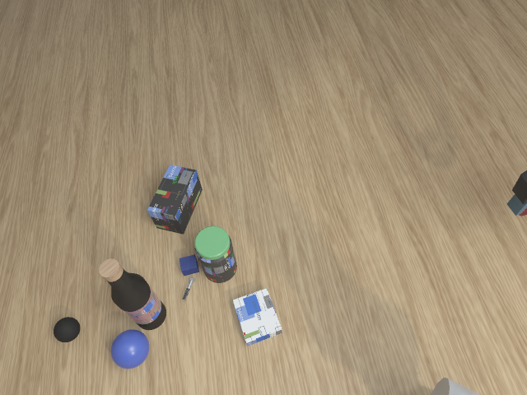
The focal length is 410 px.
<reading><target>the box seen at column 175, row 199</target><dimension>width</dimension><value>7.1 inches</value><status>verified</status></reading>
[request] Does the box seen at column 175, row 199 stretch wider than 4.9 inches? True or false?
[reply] true
